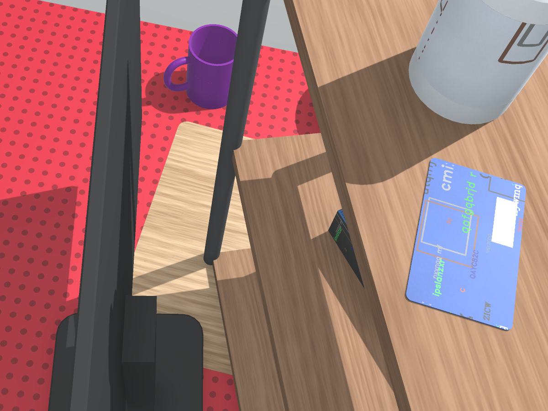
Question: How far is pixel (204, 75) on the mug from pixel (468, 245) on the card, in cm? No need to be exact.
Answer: 66

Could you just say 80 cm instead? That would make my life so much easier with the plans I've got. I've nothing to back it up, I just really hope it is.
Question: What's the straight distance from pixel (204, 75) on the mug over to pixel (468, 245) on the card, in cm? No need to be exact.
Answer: 66

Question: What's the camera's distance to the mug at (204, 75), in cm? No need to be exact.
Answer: 96

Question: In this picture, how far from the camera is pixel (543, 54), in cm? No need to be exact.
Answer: 36

